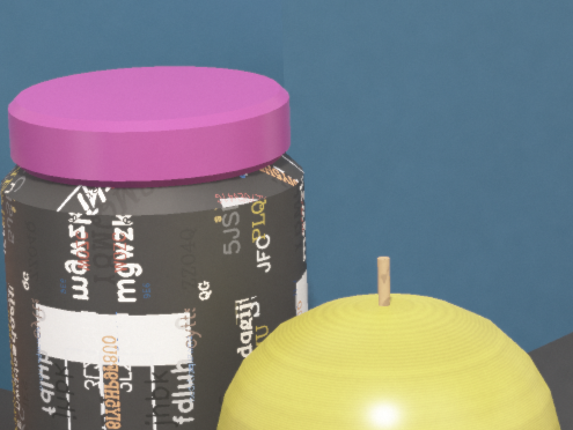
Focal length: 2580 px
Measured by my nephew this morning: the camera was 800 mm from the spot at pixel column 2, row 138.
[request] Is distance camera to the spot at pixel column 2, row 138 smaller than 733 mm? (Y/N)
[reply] N
